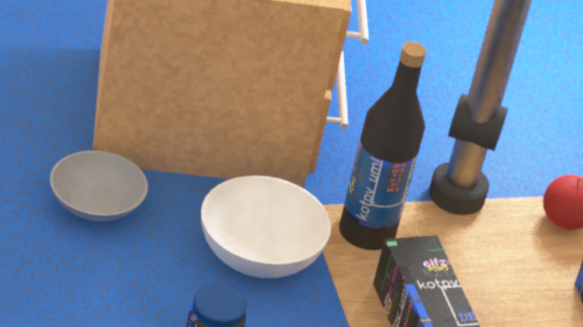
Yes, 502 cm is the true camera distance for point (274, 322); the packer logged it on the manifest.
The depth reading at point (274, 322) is 502 cm.
